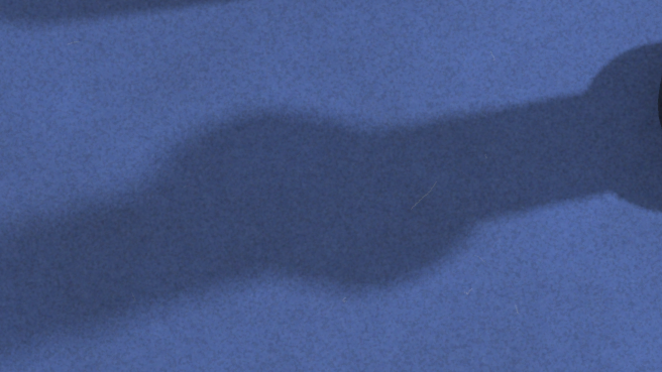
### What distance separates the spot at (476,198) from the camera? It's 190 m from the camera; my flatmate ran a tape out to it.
Roughly 193 cm. The 190 m figure must have the wrong number or unit.

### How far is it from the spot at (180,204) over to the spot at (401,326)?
about 10 cm

